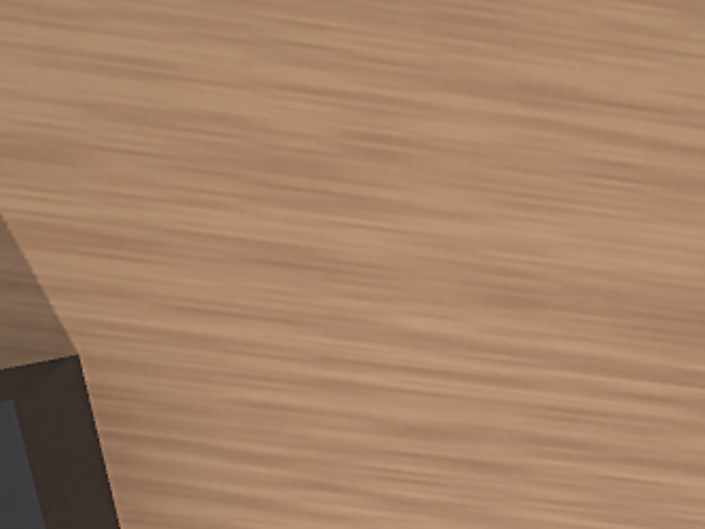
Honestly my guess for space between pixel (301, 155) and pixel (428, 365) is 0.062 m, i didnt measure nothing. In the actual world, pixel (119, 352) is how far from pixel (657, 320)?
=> about 0.191 m
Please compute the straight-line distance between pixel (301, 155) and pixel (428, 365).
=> about 0.086 m
